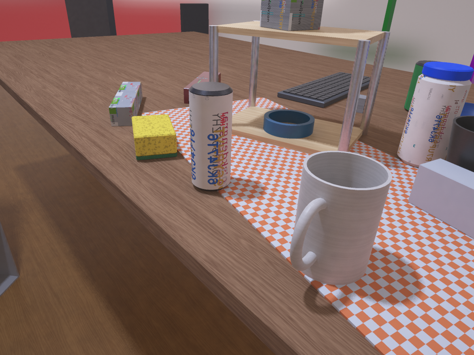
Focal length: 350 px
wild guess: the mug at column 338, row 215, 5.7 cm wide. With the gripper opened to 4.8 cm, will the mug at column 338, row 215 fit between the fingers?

No.

